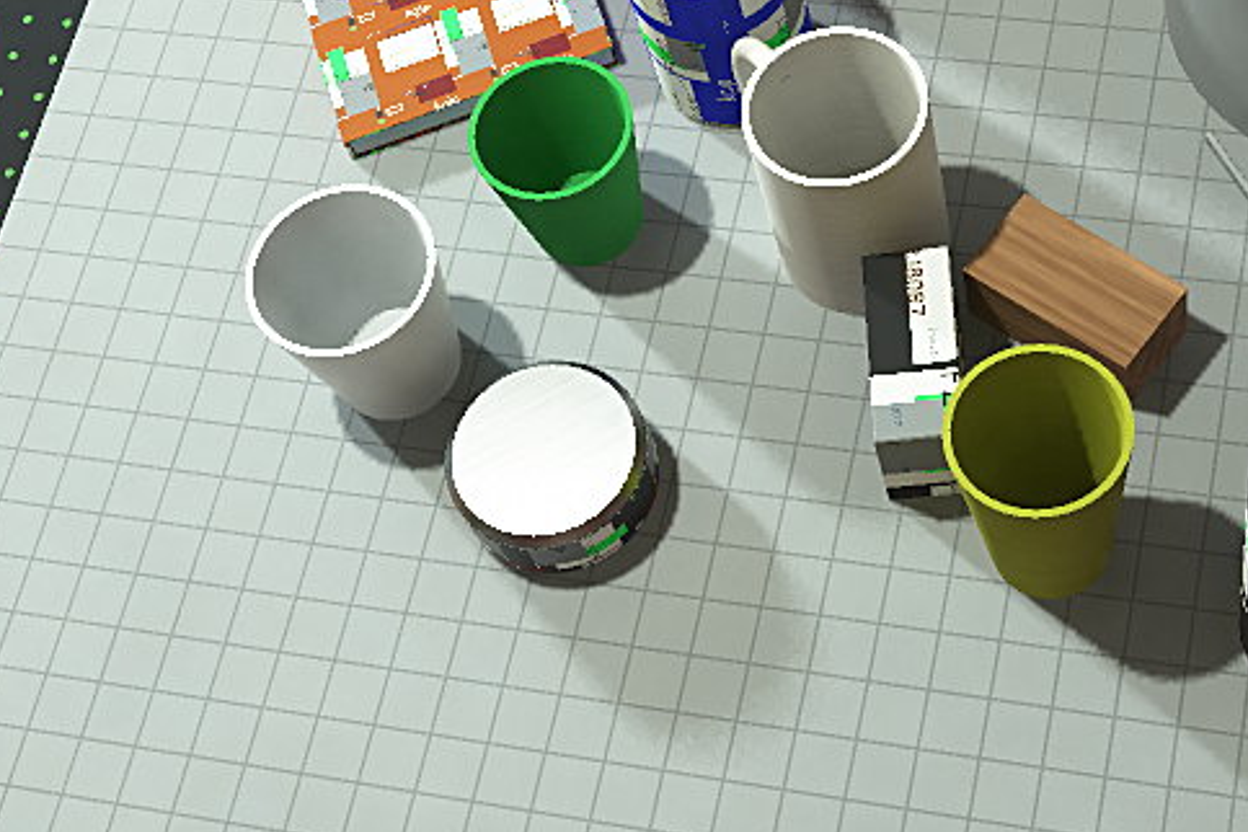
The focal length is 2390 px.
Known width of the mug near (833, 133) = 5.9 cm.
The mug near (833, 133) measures 5.9 cm across.
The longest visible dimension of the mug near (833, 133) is 8.4 cm.
